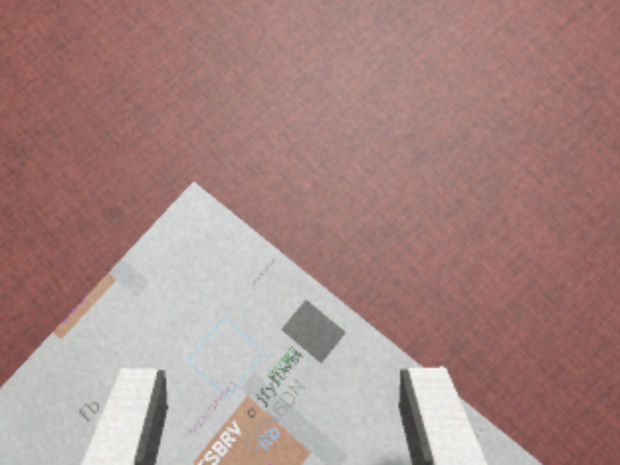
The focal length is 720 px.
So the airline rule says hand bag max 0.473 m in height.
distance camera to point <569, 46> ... 0.268 m.
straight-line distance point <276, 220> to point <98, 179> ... 0.063 m.
